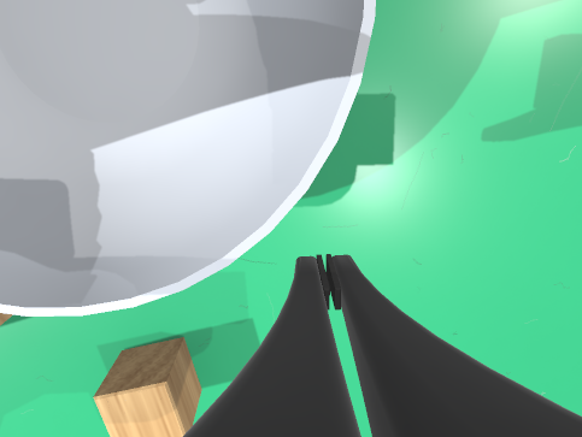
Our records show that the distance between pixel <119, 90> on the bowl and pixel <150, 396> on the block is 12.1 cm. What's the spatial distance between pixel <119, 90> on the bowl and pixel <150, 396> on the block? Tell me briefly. No need to estimate: it's 12.1 cm.
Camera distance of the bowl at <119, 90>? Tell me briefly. 14.4 cm from the camera.
